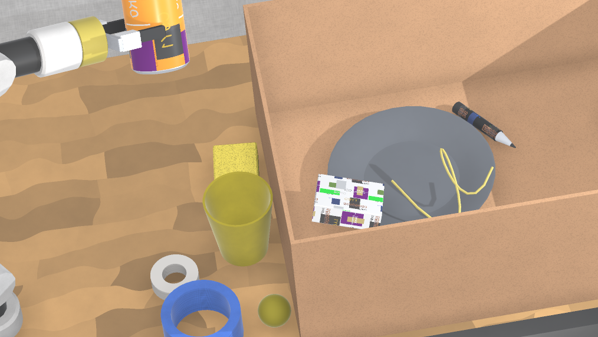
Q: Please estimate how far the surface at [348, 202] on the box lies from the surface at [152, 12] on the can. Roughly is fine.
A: 0.4 m
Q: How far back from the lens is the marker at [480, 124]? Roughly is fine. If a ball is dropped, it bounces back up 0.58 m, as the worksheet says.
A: 3.4 m
